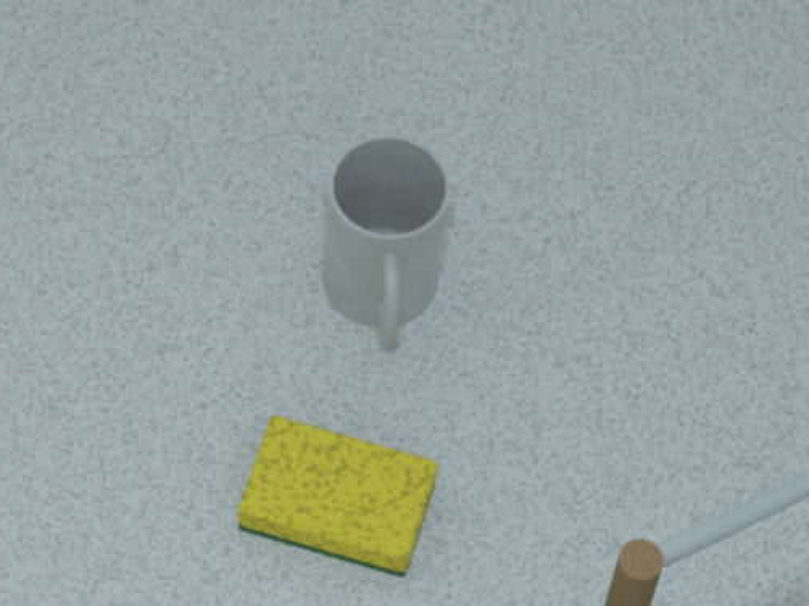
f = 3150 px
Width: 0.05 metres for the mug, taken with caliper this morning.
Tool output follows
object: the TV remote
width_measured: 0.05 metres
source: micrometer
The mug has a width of 0.05 metres.
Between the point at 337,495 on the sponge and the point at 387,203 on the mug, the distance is 0.15 metres.
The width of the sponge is 0.05 metres.
